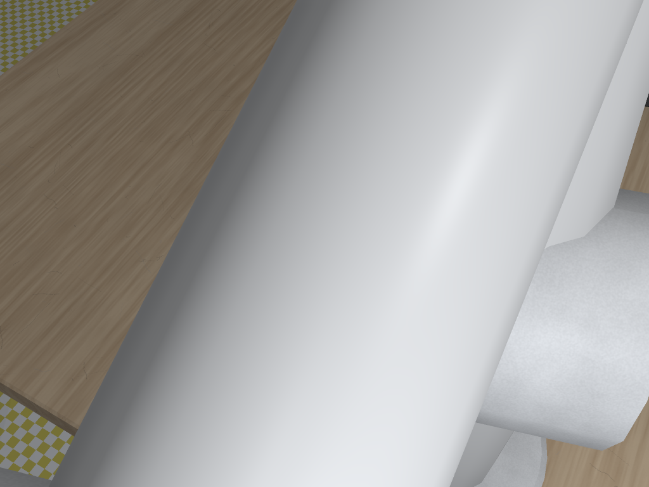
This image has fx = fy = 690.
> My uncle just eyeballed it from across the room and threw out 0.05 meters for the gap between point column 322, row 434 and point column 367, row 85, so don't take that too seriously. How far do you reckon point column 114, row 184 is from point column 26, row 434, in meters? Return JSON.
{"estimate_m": 1.02}
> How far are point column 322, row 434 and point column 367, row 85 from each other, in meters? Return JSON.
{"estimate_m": 0.06}
